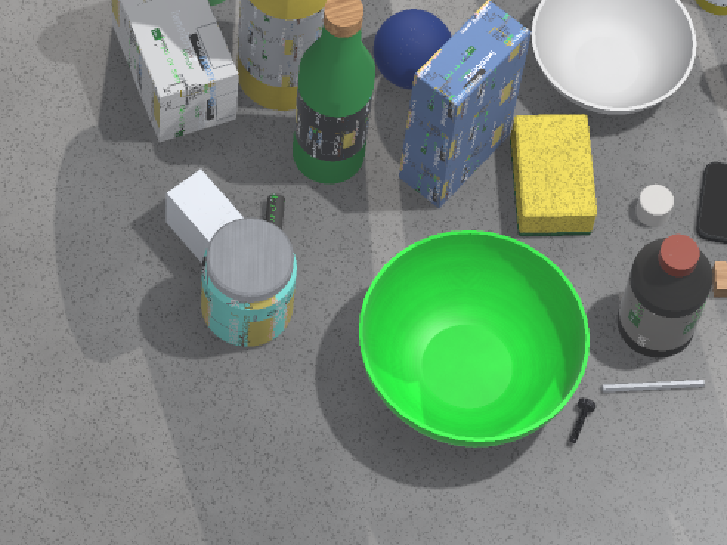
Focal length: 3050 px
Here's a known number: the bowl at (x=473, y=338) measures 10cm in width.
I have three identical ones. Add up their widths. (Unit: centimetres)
30cm.
